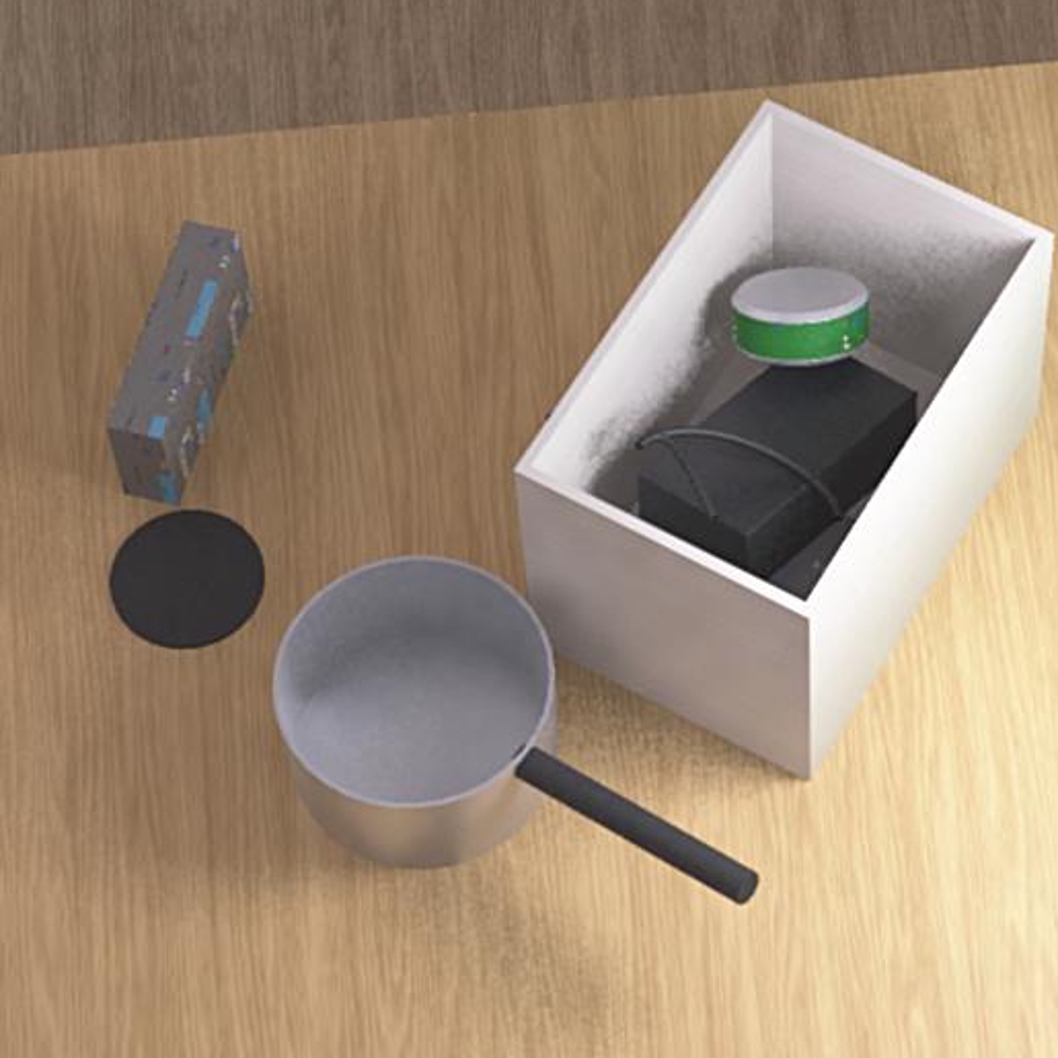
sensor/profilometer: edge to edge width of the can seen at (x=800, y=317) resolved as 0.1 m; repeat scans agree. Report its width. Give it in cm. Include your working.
True size = 10.0 cm (as stated)
There's nothing to calculate: the width is 10.0 cm.
